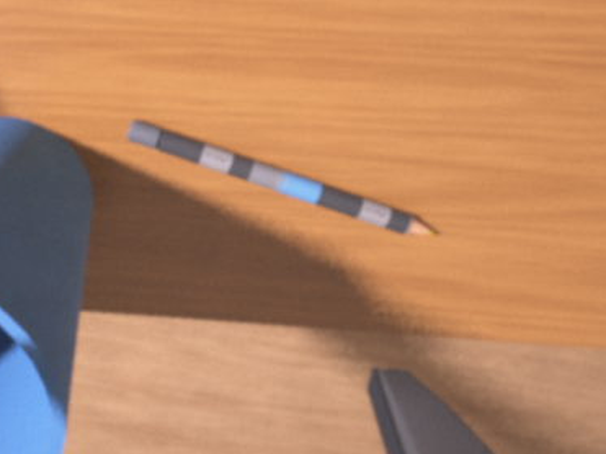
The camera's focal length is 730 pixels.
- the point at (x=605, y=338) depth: 29.2 cm.
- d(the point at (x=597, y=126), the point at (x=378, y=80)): 7 cm.
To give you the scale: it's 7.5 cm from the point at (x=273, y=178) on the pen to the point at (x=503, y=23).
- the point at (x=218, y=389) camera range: 110.8 cm.
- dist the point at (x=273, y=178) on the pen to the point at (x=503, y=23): 7.5 cm.
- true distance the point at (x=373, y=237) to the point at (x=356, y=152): 3 cm.
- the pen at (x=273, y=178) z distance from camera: 22.1 cm.
